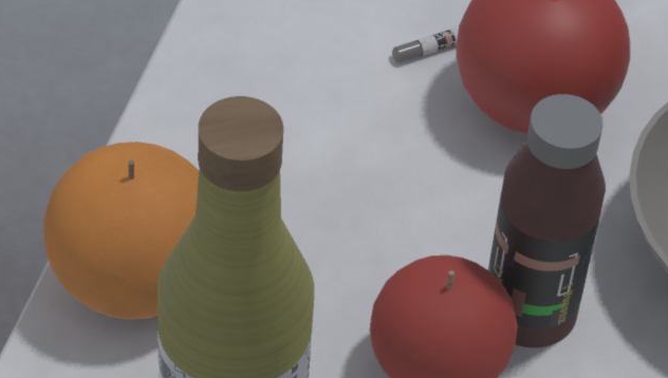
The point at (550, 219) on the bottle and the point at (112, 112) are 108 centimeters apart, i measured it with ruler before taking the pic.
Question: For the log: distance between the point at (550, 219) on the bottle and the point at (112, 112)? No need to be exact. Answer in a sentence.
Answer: The 3D distance between the point at (550, 219) on the bottle and the point at (112, 112) comes to 108 centimeters.

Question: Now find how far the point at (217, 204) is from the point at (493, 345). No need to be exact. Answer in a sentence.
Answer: The distance from the point at (493, 345) to the point at (217, 204) is 20 centimeters.

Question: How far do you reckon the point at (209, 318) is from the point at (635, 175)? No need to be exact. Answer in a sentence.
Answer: The 3D distance between the point at (209, 318) and the point at (635, 175) comes to 27 centimeters.

